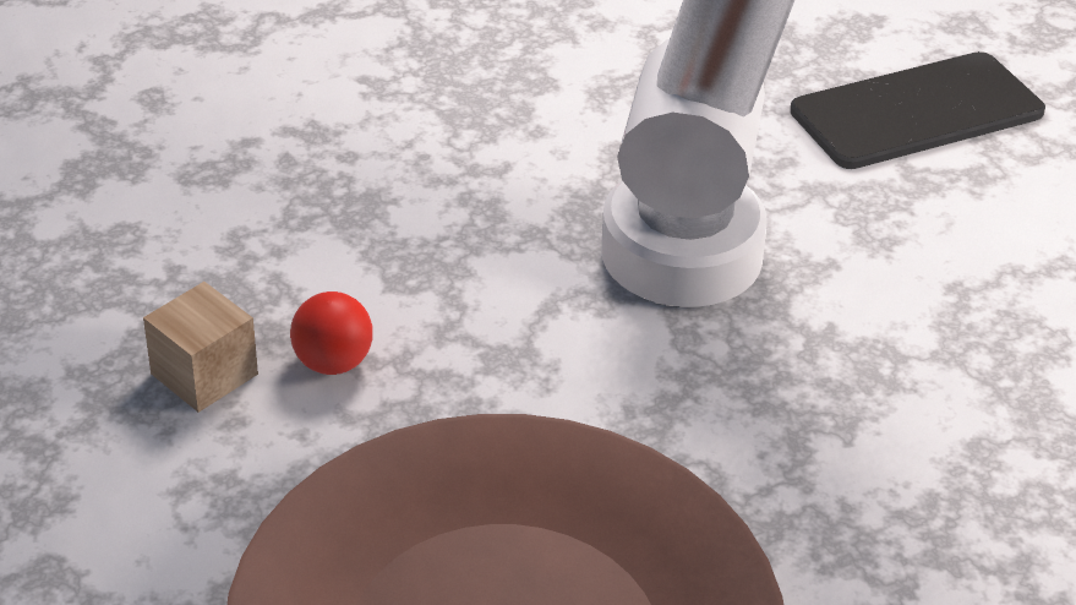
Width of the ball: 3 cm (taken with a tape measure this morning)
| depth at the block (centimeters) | 69 |
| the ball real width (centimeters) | 3 |
